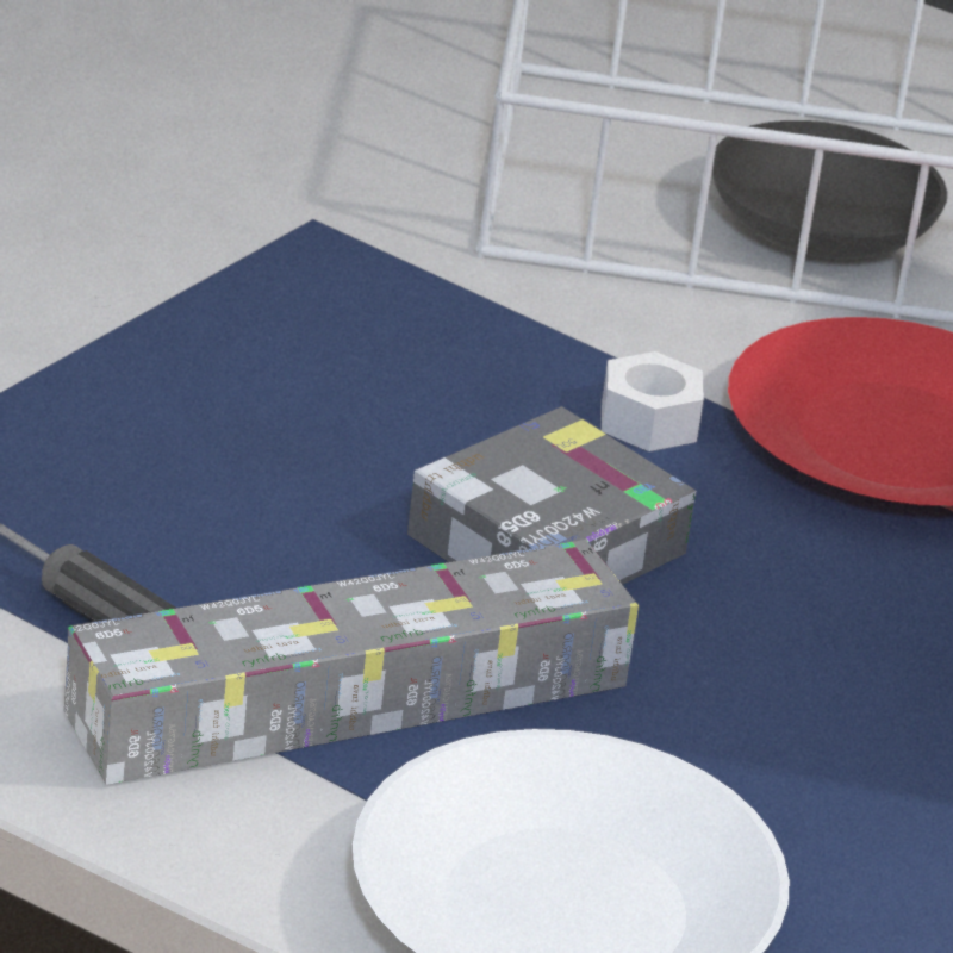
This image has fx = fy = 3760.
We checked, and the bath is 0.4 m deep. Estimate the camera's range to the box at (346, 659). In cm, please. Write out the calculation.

Actual size: about 5.5 cm
Edges: (338, 582), (364, 735)
Size in the image = sqrt((364 - 338)^2 + (735 - 582)^2) = 155 px
Distance from the camera = focal length * actual size / size in the image = 3760 * 5.5 / 155 = 133.4 cm
